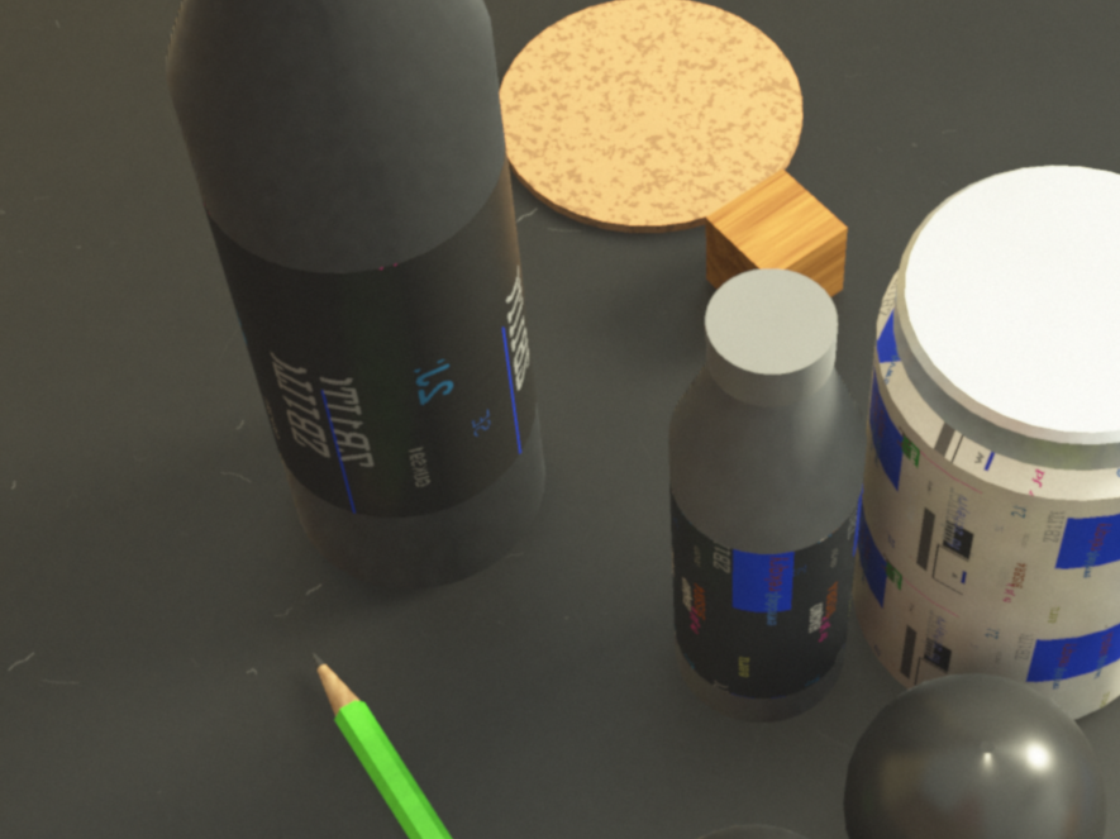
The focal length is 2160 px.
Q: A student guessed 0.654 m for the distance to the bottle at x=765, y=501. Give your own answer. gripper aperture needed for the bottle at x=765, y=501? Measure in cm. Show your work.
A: Depth: about 53.1 cm
Edge pixels: (670, 495), (861, 495)
Span in pixels = 861 - 670 = 191 px
Real span = depth * span in pixels / focal length = 53.1 * 191 / 2160 = 4.7 cm
